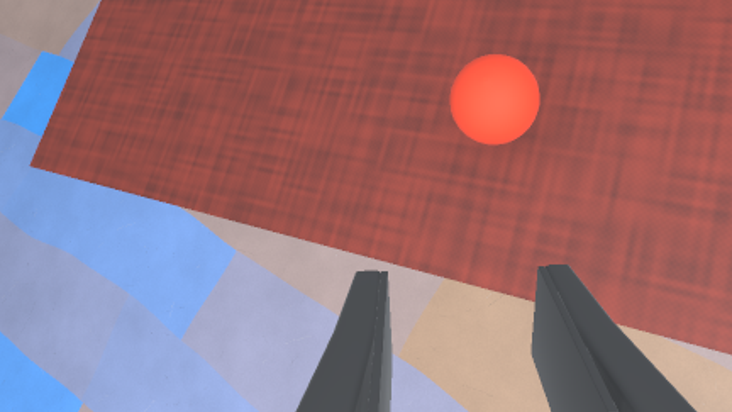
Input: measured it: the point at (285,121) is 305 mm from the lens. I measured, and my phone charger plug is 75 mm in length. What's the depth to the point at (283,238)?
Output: It's 285 mm away.
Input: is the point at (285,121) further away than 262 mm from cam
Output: Yes.
